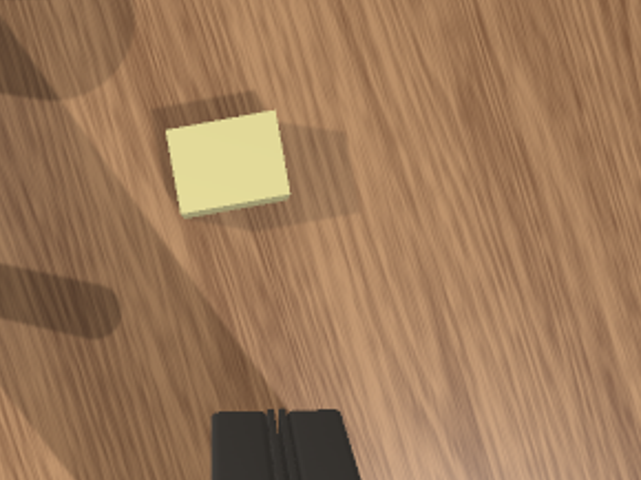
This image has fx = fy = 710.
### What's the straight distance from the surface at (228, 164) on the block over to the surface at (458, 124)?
12 centimeters.

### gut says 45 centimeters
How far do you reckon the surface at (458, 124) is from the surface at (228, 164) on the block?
12 centimeters.

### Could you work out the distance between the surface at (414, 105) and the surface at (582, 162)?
9 centimeters.

